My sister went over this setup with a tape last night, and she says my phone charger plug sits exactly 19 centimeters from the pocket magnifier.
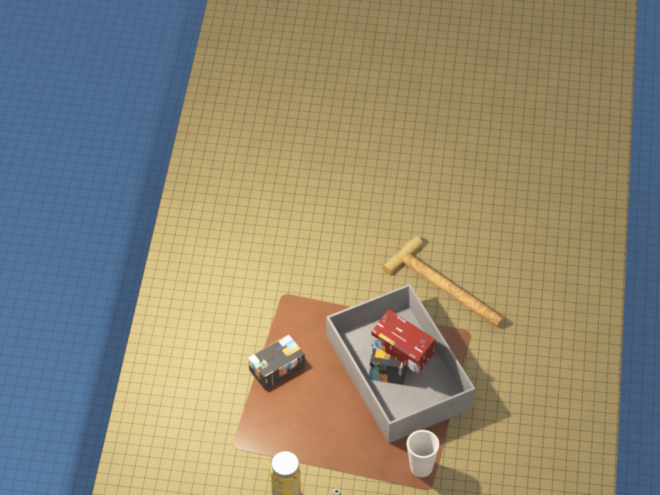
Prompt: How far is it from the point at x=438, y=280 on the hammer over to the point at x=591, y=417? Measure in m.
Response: 0.46 meters

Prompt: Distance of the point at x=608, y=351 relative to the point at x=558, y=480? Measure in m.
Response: 0.35 meters

